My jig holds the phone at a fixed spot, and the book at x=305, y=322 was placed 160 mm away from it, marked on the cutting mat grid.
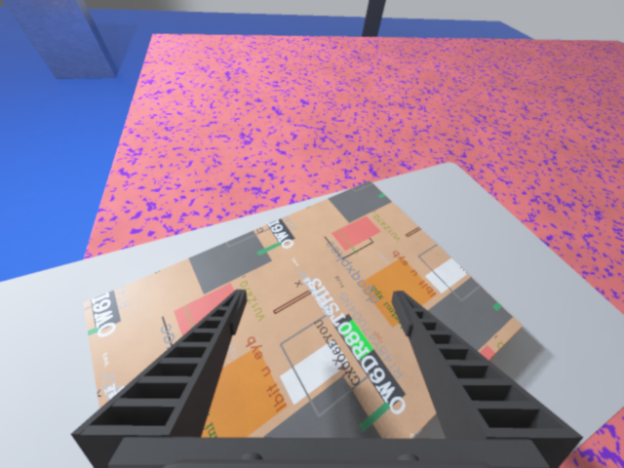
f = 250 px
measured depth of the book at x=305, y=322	160 mm
